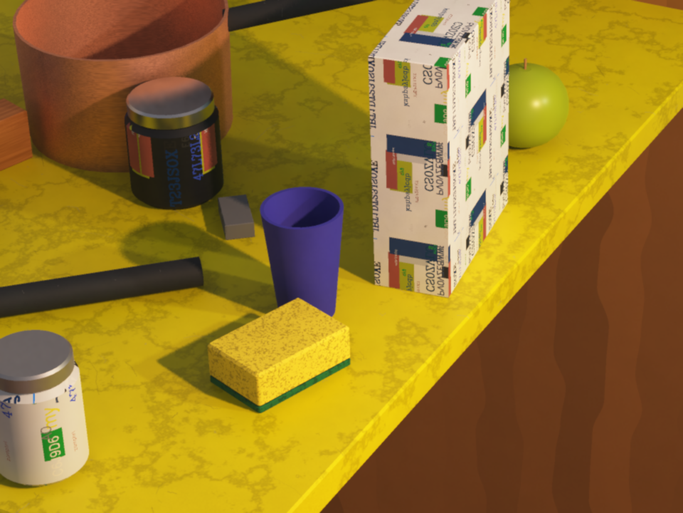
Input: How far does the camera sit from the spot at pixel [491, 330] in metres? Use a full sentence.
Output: Along the camera's viewing axis, the spot at pixel [491, 330] is 2.5 m out.
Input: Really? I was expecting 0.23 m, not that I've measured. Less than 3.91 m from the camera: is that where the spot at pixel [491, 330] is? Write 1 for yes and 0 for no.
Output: 1
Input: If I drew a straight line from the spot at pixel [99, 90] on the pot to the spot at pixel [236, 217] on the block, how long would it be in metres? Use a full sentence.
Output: From the spot at pixel [99, 90] on the pot to the spot at pixel [236, 217] on the block it is 0.18 m.
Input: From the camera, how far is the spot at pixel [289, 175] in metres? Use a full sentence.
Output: Seen from the camera, the spot at pixel [289, 175] lies at a depth of 1.89 m.
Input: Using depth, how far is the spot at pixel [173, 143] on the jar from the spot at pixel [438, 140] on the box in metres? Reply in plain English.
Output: Straight-line distance, the spot at pixel [173, 143] on the jar to the spot at pixel [438, 140] on the box: 0.28 m.
